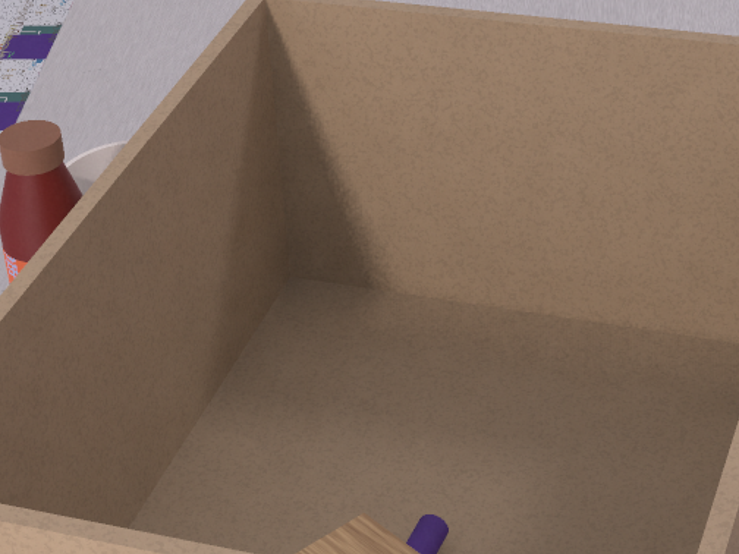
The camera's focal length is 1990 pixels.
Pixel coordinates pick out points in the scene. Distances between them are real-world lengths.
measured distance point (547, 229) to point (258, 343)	16 centimeters
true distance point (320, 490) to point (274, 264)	16.6 centimeters
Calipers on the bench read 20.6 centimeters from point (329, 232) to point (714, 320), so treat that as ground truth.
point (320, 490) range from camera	93.3 centimeters
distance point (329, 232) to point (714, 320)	20.6 centimeters
